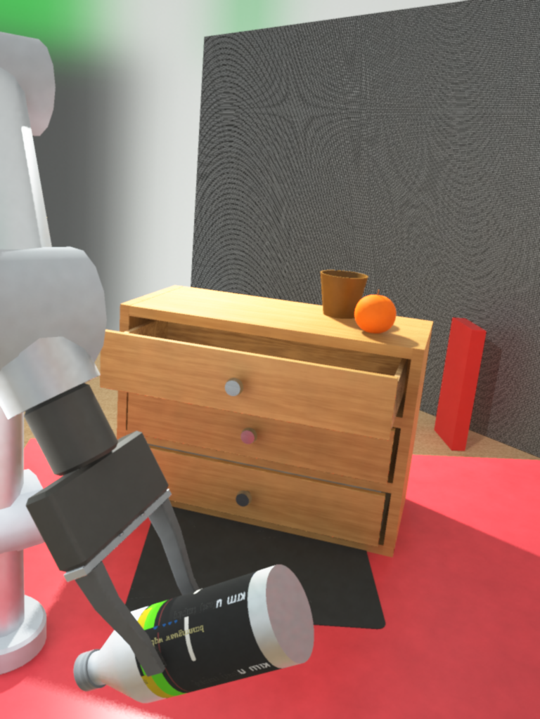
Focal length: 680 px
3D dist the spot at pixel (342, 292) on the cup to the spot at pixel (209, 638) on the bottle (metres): 0.802
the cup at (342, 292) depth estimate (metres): 1.199
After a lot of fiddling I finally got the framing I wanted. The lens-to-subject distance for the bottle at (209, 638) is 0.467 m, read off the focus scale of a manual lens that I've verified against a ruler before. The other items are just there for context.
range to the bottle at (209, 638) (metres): 0.467
